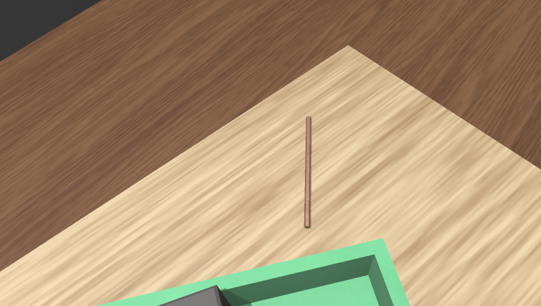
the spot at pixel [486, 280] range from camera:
180 mm
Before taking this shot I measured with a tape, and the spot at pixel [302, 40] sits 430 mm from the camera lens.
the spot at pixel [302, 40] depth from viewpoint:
430 mm
